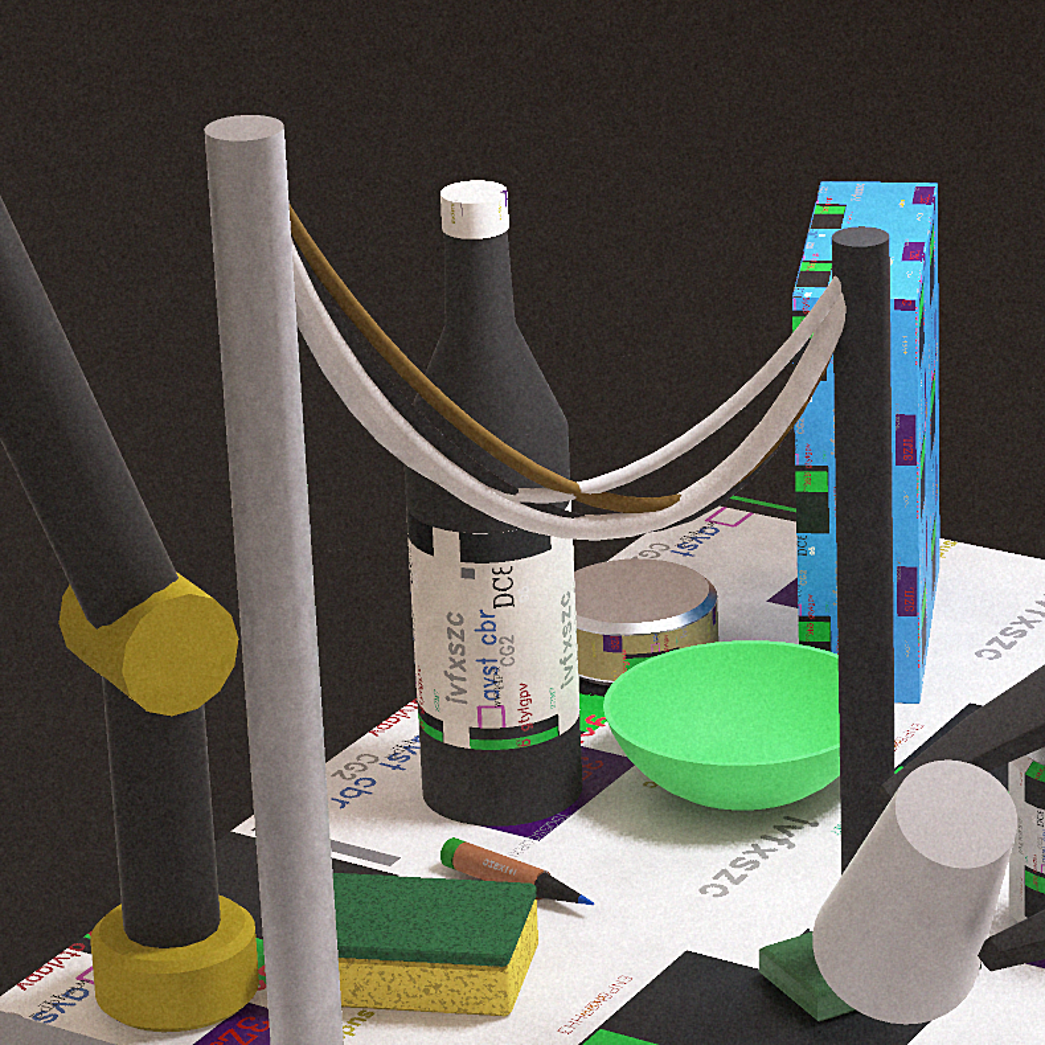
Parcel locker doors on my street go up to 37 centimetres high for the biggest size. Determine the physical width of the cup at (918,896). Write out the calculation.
Distance: about 171.4 cm
Edge pixels: (845, 870), (993, 910)
Apparent size = sqrt((993 - 845)^2 + (910 - 870)^2) = 153 px
Focal length: about 4540 px
Actual size = distance * apparent size / focal length = 171.4 * 153 / 4540 = 5.8 cm
